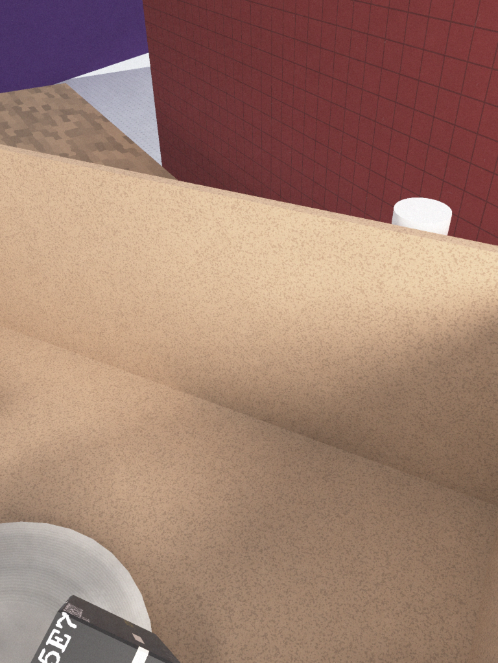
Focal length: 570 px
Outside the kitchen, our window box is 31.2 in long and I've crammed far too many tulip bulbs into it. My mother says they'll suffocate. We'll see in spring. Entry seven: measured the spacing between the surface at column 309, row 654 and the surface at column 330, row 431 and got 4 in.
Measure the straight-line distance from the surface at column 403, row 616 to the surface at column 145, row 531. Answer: about 4.4 in
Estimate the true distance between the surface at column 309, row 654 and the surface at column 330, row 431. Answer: 4 in
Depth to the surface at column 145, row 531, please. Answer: about 9.9 in
